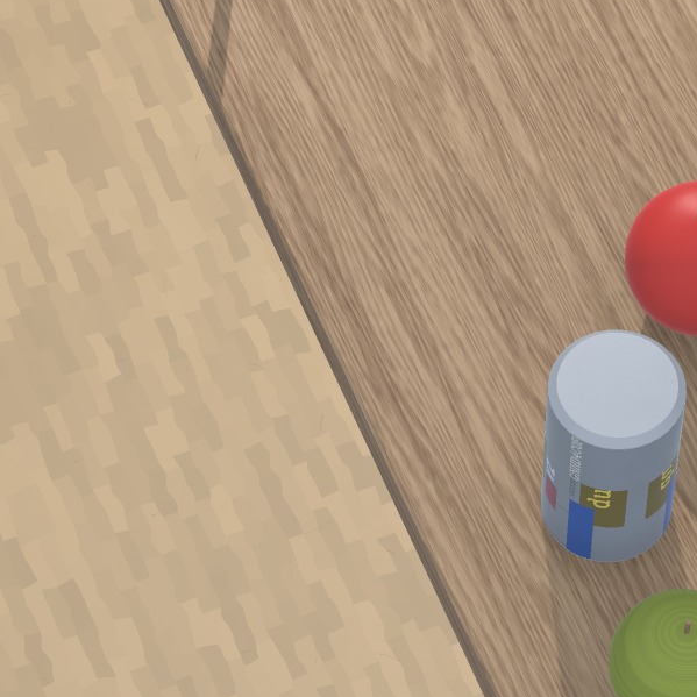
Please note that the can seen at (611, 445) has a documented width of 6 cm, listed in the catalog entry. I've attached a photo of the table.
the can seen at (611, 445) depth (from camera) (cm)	150
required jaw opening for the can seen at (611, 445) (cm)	6
